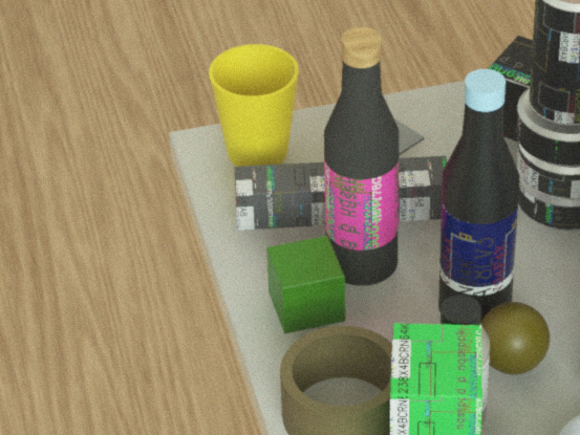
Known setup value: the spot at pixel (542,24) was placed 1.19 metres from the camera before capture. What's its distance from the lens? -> The spot at pixel (542,24) is at a depth of 1.19 metres.
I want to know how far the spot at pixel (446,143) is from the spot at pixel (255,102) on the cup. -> Going straight from the spot at pixel (255,102) on the cup to the spot at pixel (446,143) covers 0.15 metres.
